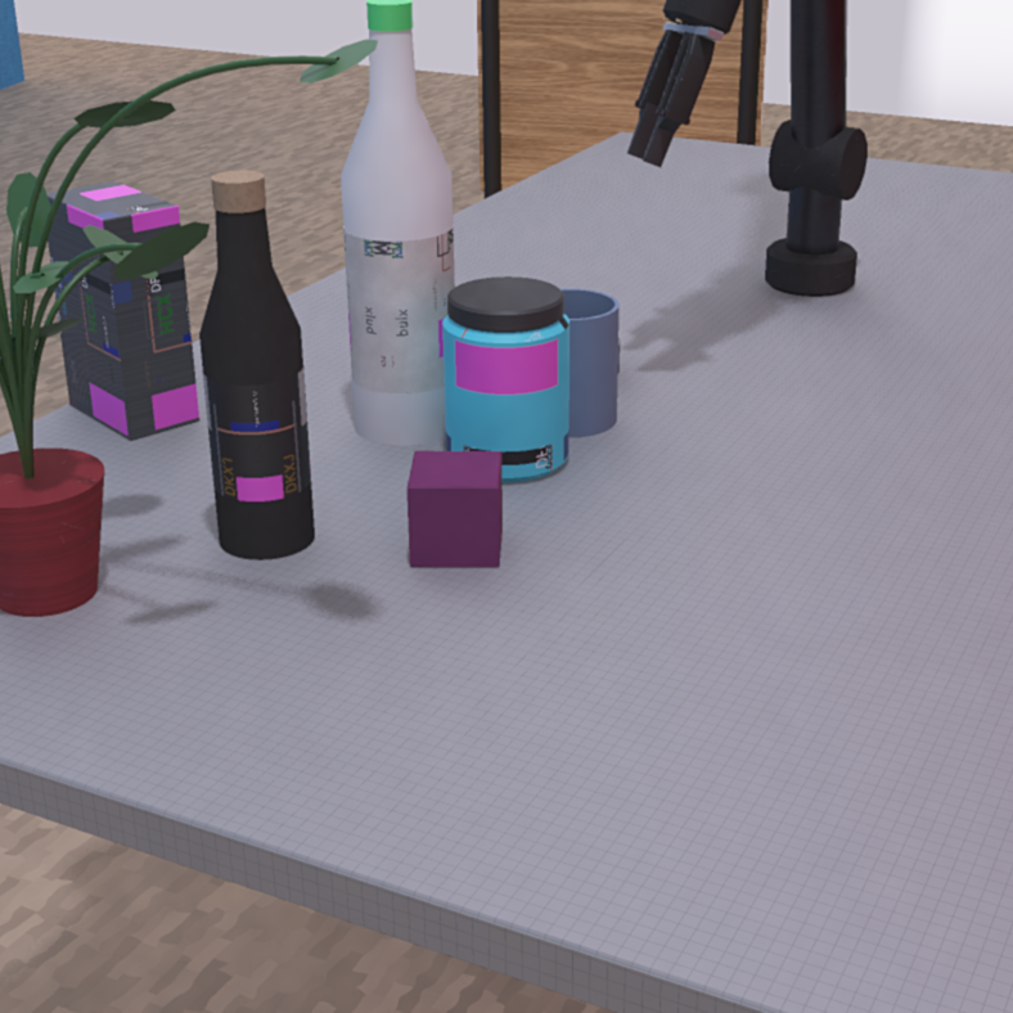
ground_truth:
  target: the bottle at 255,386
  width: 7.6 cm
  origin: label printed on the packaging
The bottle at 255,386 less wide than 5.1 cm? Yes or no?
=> No.
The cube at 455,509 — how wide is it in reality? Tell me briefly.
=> The span of the cube at 455,509 from edge to edge is 7.3 cm.
